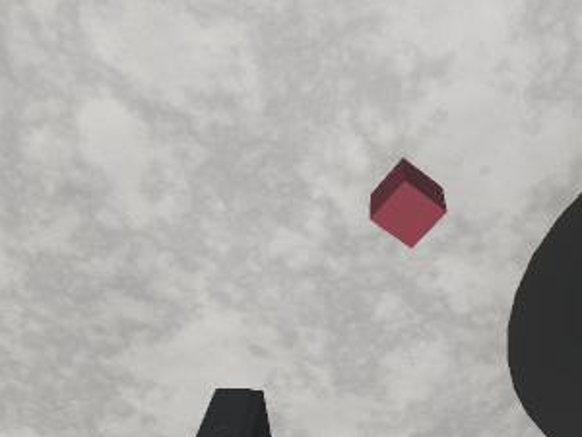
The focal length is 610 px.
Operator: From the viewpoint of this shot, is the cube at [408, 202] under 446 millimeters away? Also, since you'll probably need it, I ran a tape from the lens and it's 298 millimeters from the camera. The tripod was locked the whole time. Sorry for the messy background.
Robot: yes
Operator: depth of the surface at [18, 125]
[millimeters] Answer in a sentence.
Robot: The camera is 337 millimeters from the surface at [18, 125].
